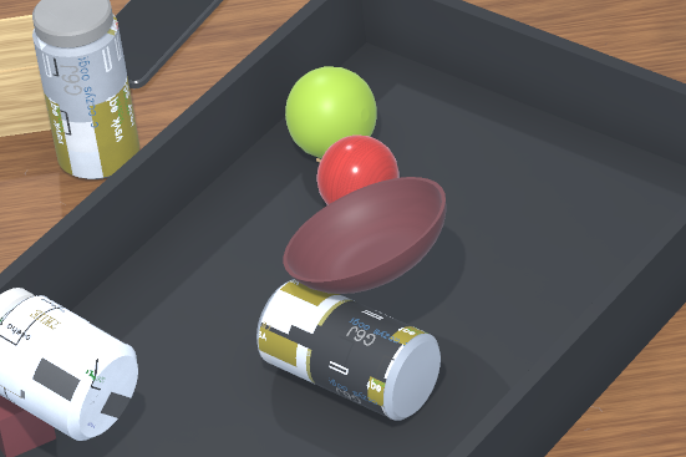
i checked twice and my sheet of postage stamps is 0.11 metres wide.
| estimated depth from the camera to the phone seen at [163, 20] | 2.66 metres |
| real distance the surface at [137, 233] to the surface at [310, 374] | 0.23 metres |
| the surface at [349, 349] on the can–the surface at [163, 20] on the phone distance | 0.5 metres |
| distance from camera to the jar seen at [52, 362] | 2.21 metres |
